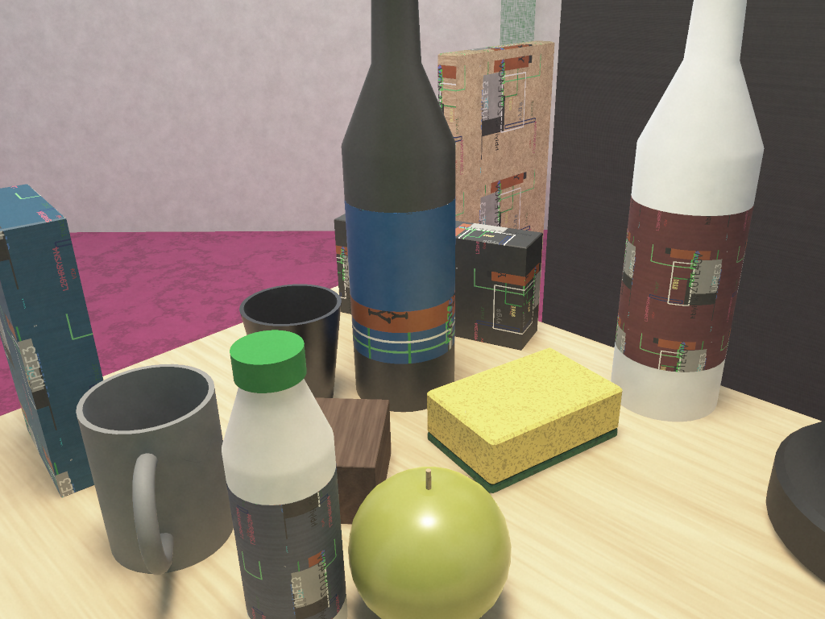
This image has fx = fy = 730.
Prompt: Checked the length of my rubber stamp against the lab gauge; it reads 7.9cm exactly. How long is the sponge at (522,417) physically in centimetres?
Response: 12.4

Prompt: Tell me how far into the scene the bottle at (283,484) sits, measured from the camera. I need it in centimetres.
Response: 29.7

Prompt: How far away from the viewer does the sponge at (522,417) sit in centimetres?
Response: 44.8

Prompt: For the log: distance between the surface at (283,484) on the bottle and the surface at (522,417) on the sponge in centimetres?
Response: 19.4

